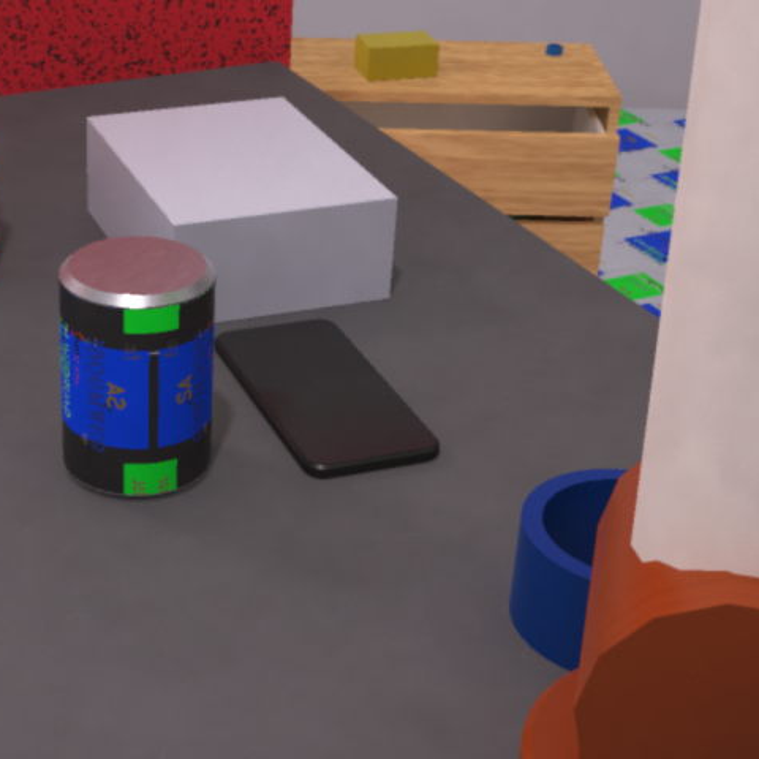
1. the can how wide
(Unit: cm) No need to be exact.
7 cm
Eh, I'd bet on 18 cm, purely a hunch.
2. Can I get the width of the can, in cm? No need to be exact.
7 cm
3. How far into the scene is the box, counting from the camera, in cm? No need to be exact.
97 cm
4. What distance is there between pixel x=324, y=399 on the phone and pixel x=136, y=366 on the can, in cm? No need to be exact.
15 cm
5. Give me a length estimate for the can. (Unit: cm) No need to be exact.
13 cm
